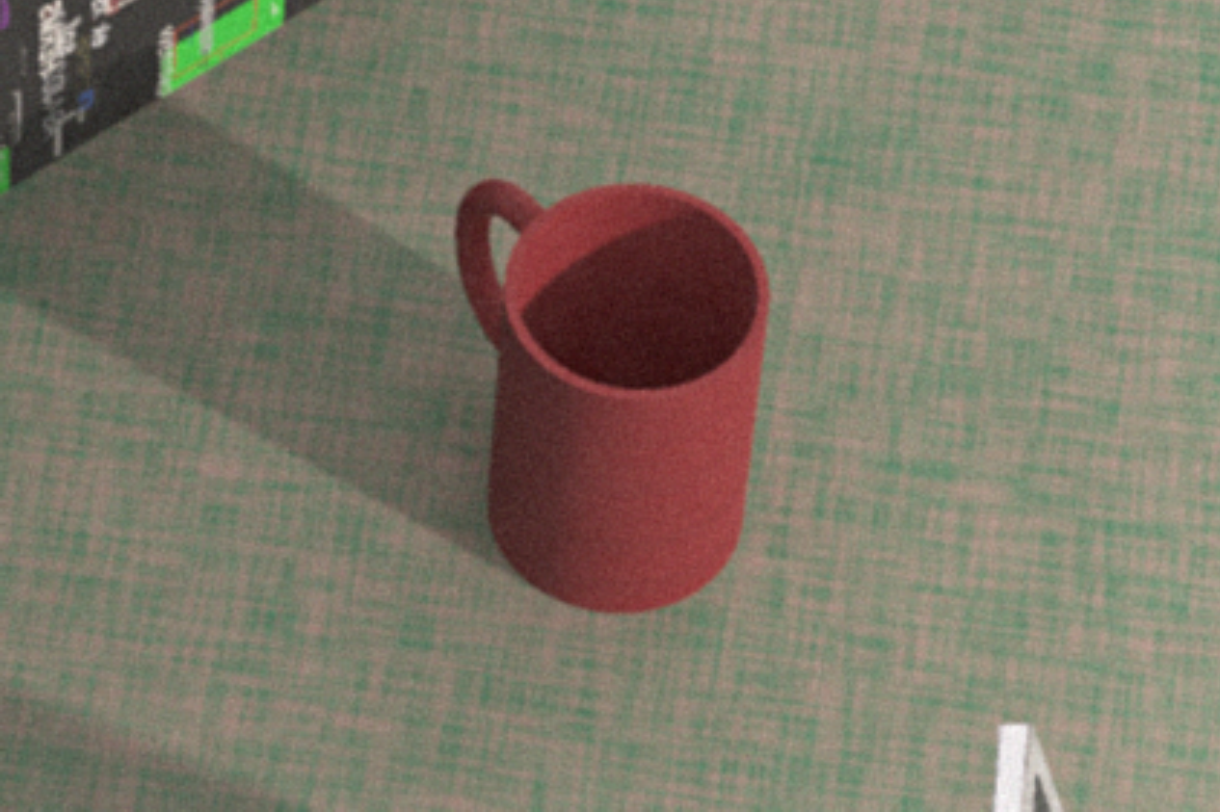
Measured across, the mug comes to 0.07 meters.
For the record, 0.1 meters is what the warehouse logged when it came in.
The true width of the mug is 0.1 meters.
